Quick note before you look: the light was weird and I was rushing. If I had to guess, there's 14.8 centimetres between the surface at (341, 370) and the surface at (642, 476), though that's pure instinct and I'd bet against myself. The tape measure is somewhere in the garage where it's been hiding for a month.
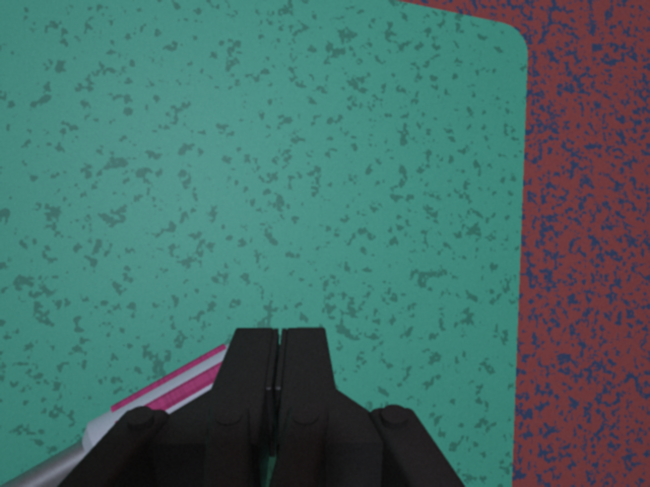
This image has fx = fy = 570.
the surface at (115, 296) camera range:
16.8 centimetres.
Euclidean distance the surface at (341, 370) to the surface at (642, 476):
11.8 centimetres.
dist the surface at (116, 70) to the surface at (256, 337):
10.2 centimetres.
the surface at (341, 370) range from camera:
18.1 centimetres.
